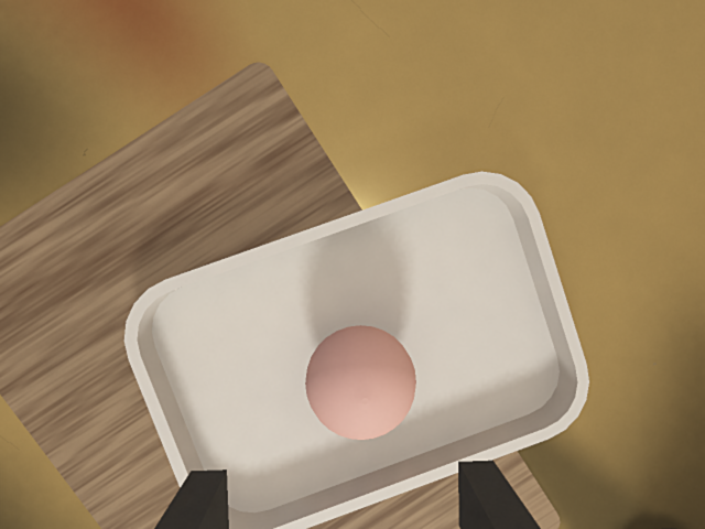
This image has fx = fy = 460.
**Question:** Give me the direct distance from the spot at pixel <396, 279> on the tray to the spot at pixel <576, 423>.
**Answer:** 168 millimetres

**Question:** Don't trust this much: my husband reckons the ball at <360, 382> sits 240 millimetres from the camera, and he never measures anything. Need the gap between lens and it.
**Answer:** 244 millimetres

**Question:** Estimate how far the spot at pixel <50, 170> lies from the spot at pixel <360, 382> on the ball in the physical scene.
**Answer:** 241 millimetres

